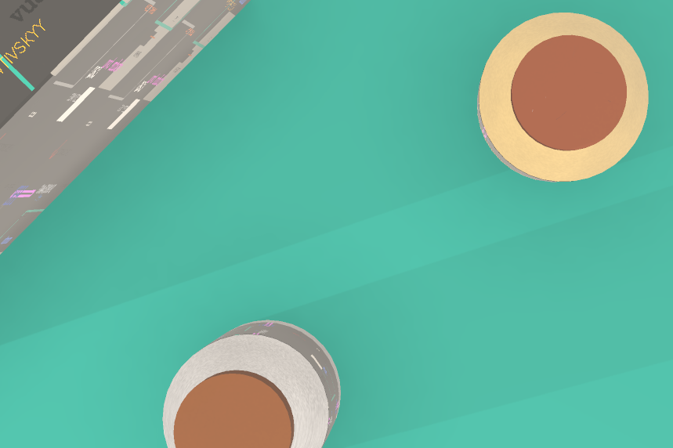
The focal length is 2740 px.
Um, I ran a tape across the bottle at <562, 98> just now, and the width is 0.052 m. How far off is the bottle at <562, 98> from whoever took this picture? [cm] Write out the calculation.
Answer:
Physical size = 5.2 cm (from the question)
Edge pixels: (477, 97), (648, 97)
Size in the image = 648 - 477 = 171 px
Depth = focal length · physical size / size in the image = 2740 · 5.2 / 171 = 83.3 cm
